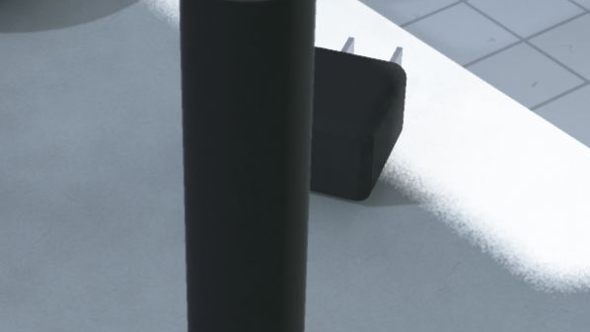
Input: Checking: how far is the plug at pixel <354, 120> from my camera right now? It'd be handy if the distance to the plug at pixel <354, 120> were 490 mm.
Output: 385 mm
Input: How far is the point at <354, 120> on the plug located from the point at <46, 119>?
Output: 84 mm
